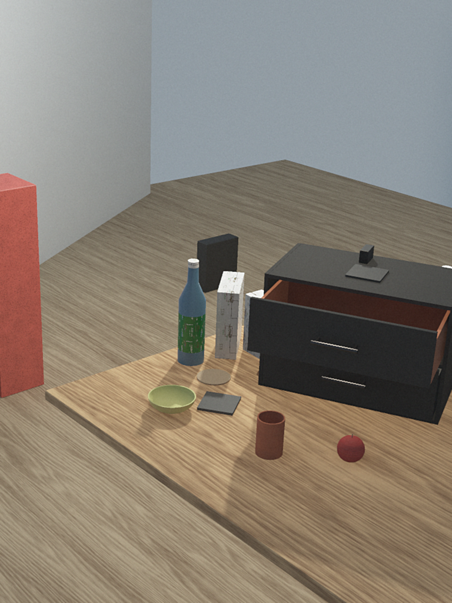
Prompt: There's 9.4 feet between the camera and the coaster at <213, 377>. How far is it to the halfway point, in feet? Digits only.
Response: 4.7

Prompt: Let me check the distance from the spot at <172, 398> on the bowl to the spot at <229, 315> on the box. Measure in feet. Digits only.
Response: 1.2

